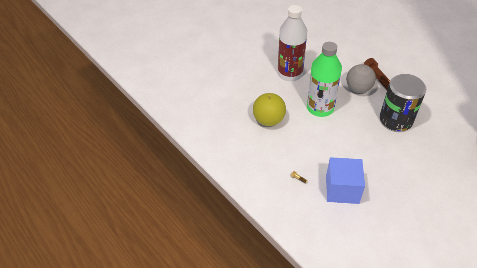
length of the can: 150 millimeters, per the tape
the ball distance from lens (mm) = 1234
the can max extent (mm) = 150
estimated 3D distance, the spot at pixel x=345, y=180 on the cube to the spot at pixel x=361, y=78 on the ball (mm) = 349
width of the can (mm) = 86
